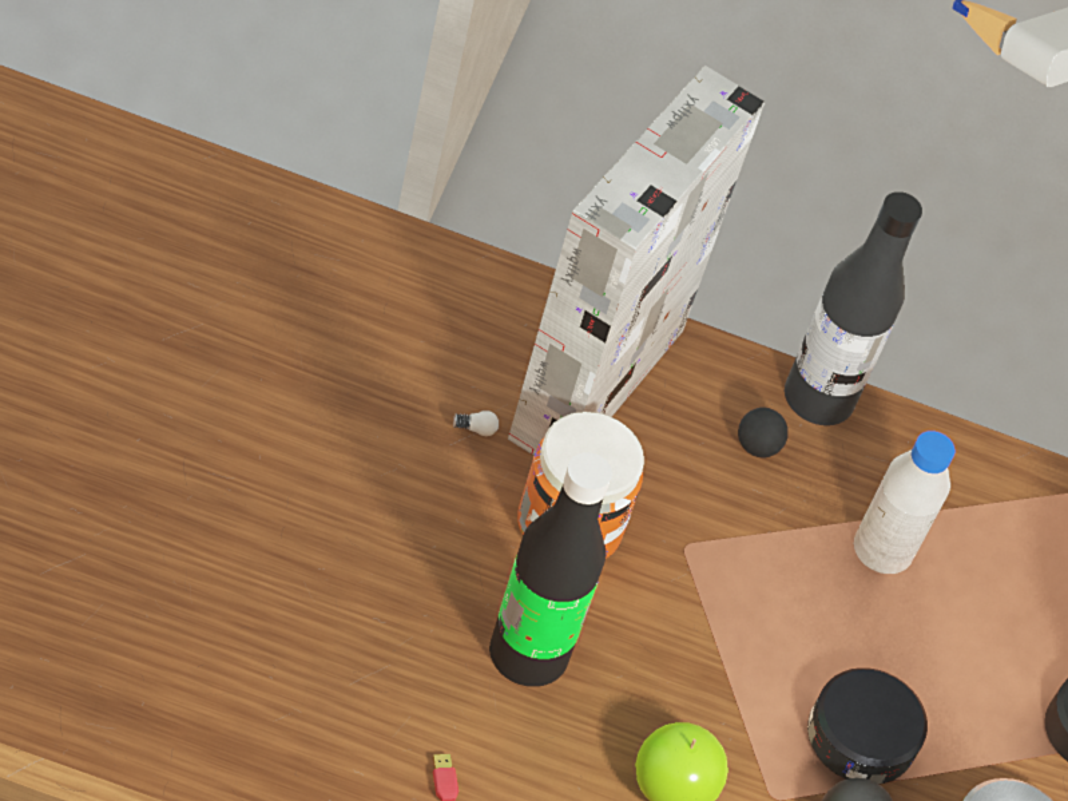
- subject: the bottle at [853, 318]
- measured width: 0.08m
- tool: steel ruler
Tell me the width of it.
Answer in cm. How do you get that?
Actual size ≈ 8.0 cm (your figure)
There's nothing to calculate: the width is 8.0 cm.
